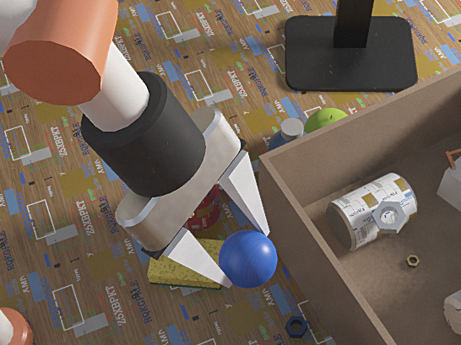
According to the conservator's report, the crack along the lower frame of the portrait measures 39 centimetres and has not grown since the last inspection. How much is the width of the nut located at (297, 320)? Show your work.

Depth: about 93.0 cm
Opposite edges: (285, 327), (306, 327)
Span in pixels = 306 - 285 = 21 px
Focal length: about 710 px
Real span = depth * span in pixels / focal length = 93.0 * 21 / 710 = 2.8 cm
